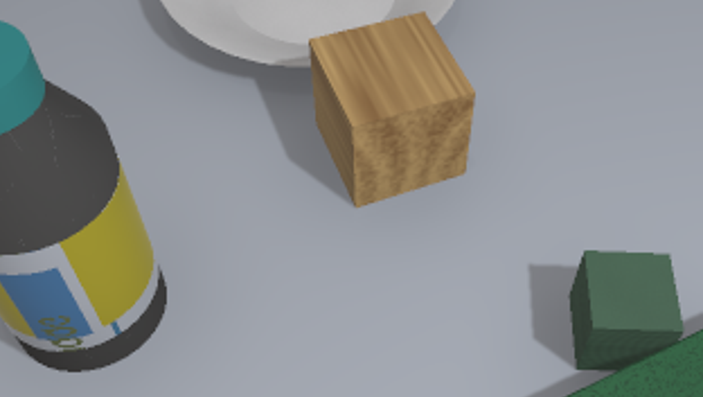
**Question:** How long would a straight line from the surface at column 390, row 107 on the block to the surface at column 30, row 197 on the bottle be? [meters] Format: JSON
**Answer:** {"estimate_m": 0.124}

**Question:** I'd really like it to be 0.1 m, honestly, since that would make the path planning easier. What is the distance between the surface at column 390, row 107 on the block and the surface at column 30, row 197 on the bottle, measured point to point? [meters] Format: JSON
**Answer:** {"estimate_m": 0.124}

